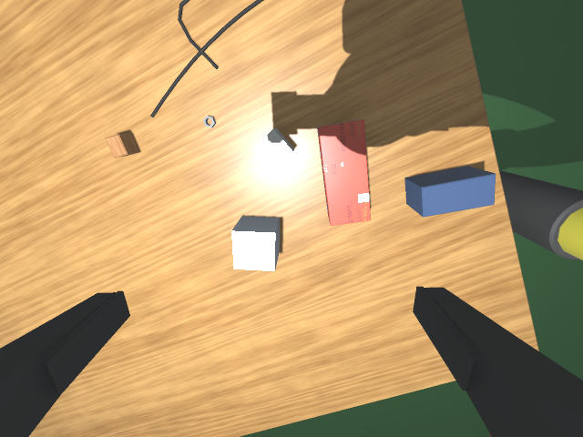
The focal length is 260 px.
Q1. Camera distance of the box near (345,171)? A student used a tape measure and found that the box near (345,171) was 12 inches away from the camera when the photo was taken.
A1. The range from the camera to the box near (345,171) is 12 inches.

